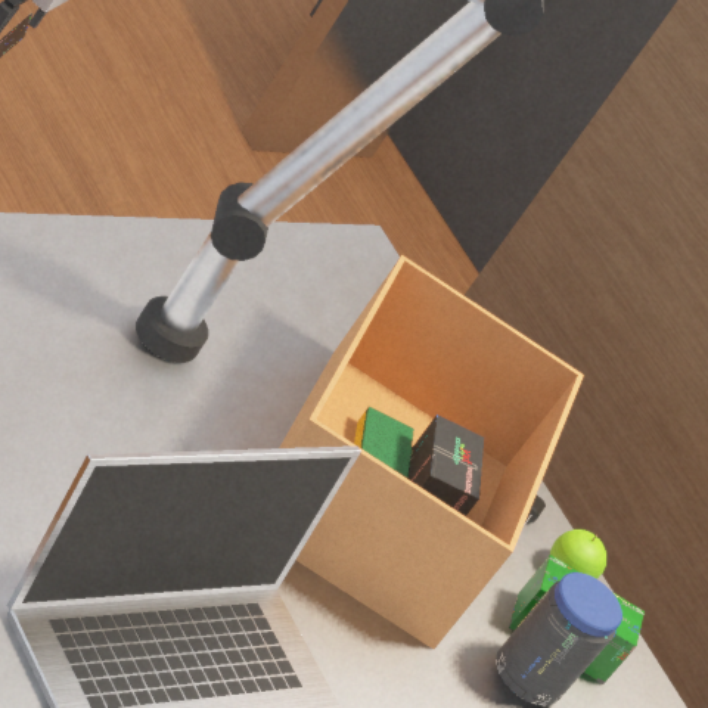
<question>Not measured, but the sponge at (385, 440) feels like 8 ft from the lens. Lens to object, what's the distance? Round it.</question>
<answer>around 10 ft</answer>
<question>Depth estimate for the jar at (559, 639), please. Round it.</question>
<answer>around 9 ft</answer>
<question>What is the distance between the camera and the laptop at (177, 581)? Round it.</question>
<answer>around 9 ft</answer>
